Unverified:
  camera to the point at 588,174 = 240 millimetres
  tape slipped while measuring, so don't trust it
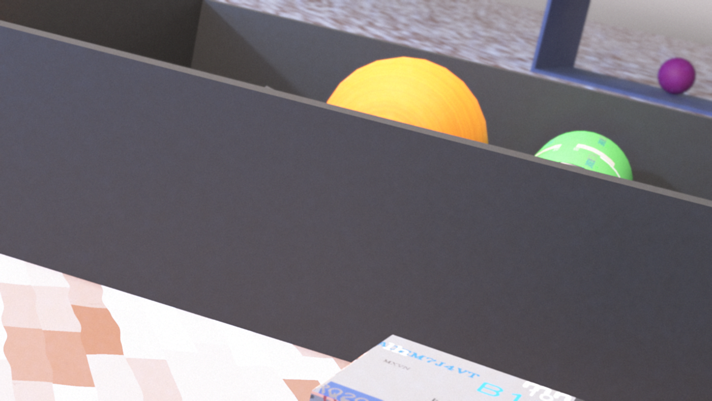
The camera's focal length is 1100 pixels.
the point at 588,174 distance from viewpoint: 314 millimetres
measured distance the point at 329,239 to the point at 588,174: 80 millimetres
